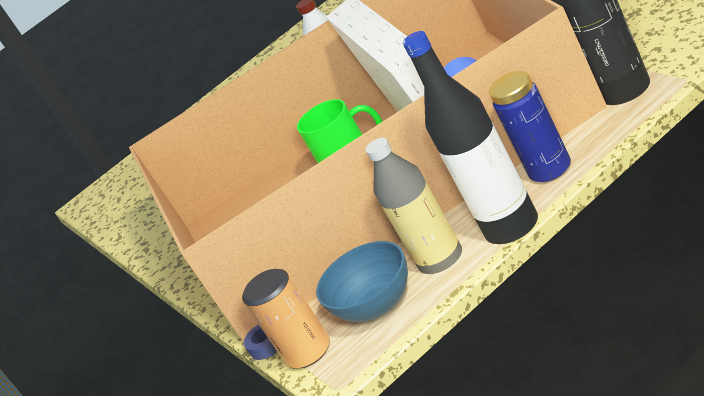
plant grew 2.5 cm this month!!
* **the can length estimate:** 13 cm
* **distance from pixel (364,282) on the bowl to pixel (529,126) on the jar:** 30 cm
